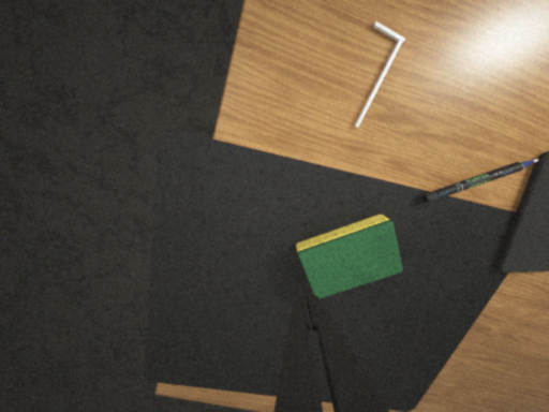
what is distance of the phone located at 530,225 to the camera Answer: It's 254 mm away.
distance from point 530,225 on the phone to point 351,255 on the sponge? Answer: Estimated: 225 mm.
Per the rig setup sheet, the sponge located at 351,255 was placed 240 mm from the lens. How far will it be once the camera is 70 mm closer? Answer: That comes to 170 mm.
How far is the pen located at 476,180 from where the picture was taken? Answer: The camera is 231 mm from the pen located at 476,180.
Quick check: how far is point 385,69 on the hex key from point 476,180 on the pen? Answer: 160 mm
